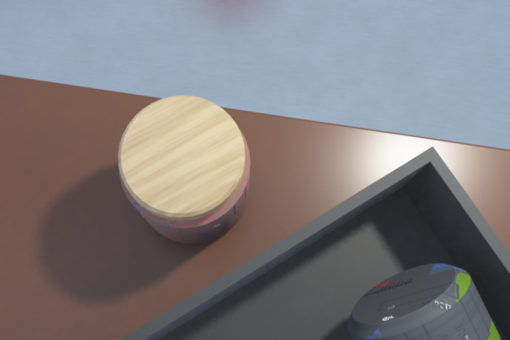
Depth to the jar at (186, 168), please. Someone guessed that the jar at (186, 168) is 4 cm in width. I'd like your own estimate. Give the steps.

Real span: about 7.7 cm
Edge pixels: (119, 169), (249, 169)
Apparent span = 249 - 119 = 130 px
Focal length: about 620 px
Distance from the camera = focal length * real span / apparent span = 620 * 7.7 / 130 = 36.7 cm
